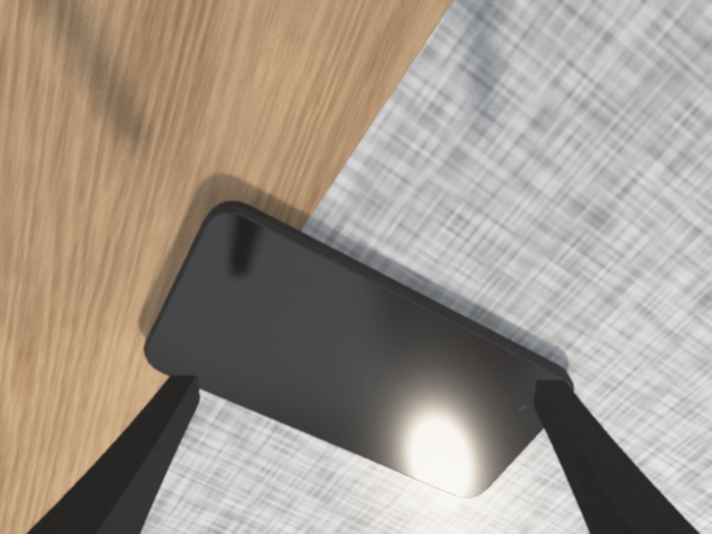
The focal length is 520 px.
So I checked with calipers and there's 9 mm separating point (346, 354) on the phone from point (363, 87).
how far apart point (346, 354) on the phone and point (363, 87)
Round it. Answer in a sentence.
Roughly 9 cm. The 9 mm figure must have the wrong number or unit.
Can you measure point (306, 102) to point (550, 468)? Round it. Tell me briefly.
Approximately 18 cm.
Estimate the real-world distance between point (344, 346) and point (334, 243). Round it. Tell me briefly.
Around 4 cm.
